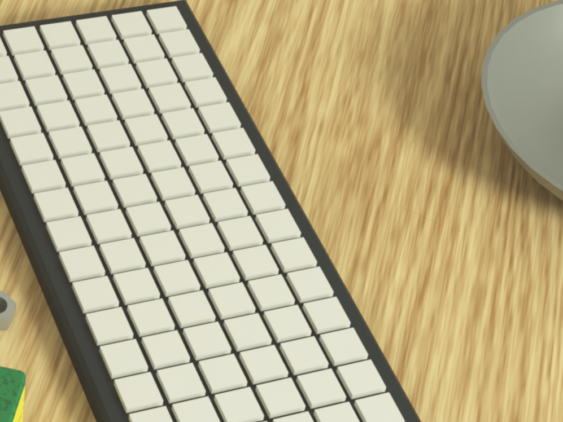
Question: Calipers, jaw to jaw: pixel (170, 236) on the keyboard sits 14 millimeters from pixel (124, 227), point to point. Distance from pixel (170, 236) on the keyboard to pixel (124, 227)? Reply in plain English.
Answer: 14 millimeters, as you mentioned.

